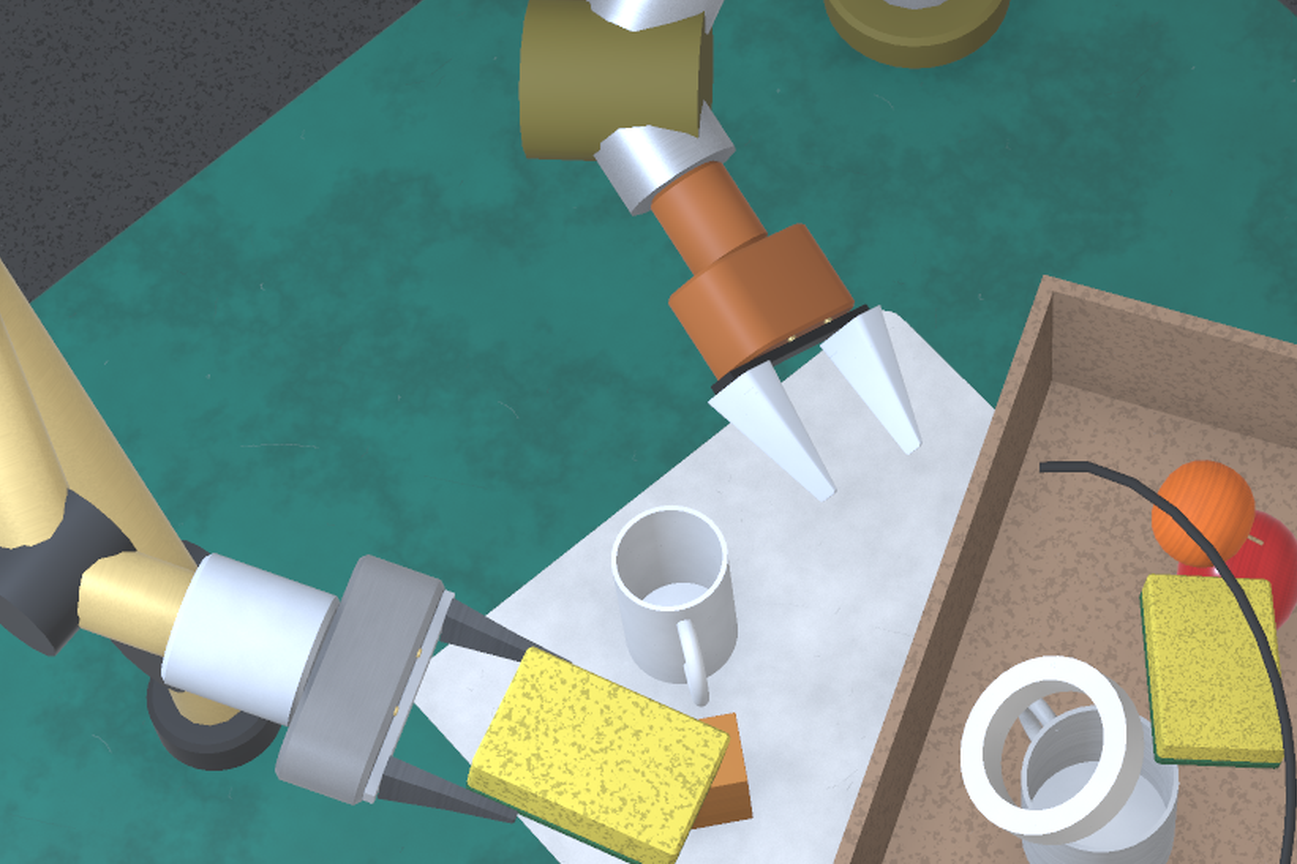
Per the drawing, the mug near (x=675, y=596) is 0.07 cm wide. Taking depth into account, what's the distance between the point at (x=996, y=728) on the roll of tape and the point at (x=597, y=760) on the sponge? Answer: 0.36 m
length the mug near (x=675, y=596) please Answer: 0.11 m
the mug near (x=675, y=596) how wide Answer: I think there's been a mix-up: it looks like 0.07 m, not 0.07 cm.
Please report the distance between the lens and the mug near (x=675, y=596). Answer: 2.6 m
